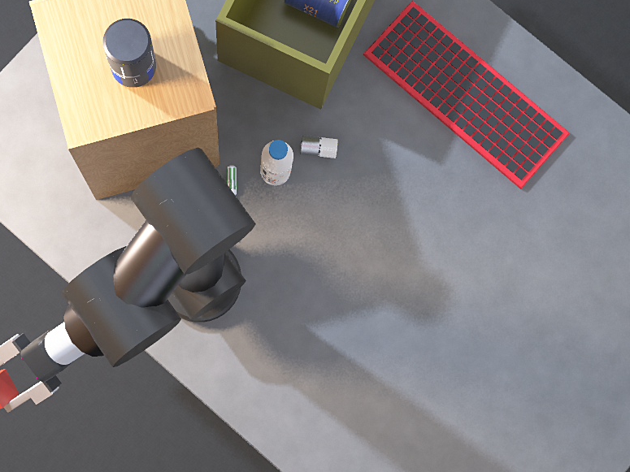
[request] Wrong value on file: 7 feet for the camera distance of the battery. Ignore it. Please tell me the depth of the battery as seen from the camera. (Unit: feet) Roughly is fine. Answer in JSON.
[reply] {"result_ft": 8}
